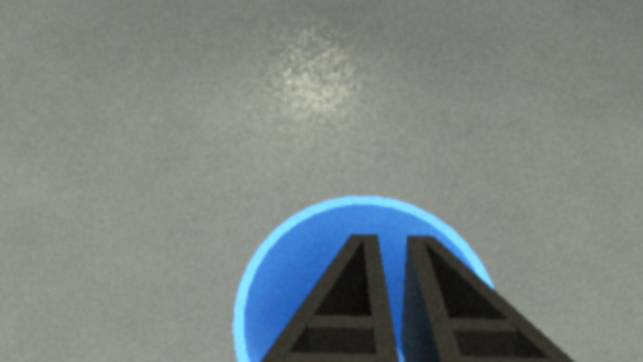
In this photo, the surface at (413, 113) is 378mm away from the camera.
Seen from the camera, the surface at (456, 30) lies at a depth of 404mm.
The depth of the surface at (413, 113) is 378mm.
